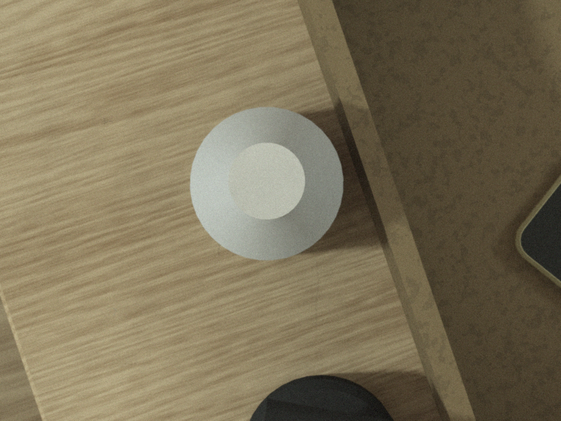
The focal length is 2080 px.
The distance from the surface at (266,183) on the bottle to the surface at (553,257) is 7 inches.
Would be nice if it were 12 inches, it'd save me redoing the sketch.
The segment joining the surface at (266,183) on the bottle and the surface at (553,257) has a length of 7 inches.
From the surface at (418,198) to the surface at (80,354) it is 7 inches.
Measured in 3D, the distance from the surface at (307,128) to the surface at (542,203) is 6 inches.
